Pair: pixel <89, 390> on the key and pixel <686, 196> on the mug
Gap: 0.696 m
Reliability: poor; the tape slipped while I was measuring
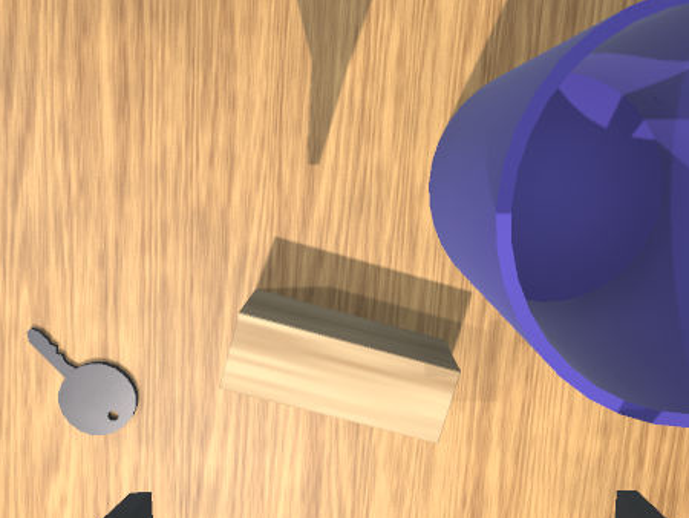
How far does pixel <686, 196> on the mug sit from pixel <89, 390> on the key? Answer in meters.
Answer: roughly 0.221 m
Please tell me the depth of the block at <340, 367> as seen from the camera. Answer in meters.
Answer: roughly 0.209 m
